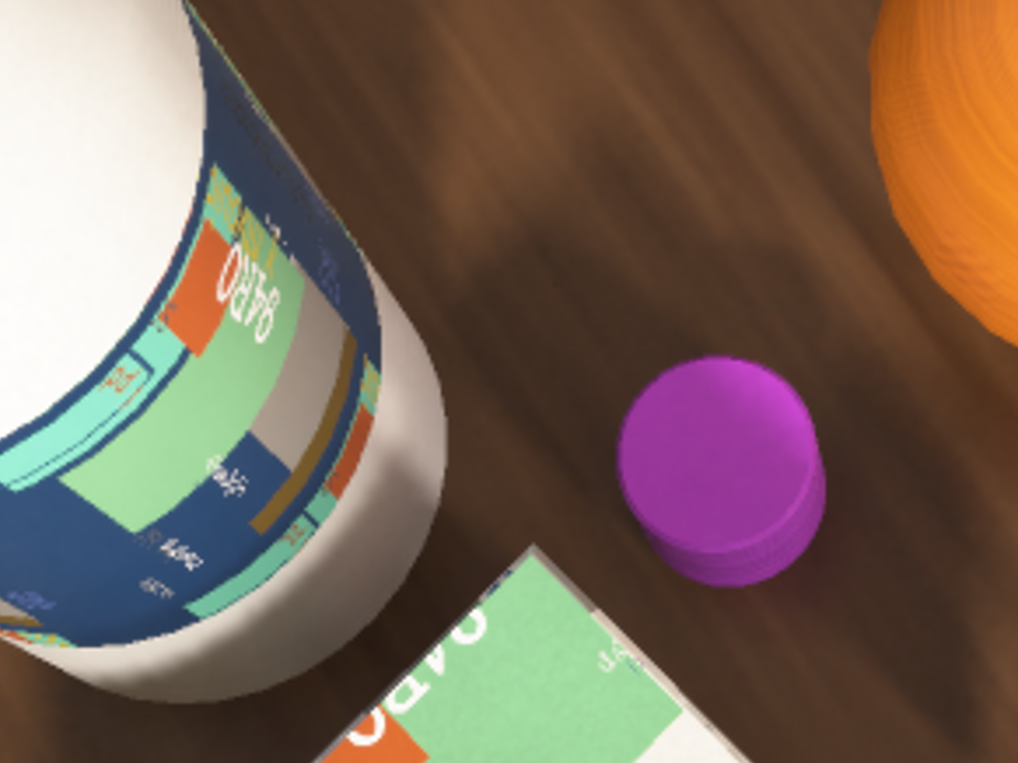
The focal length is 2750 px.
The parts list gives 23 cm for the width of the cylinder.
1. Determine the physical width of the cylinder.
About 23 millimetres, going by the photo. Is 23 cm a typo?
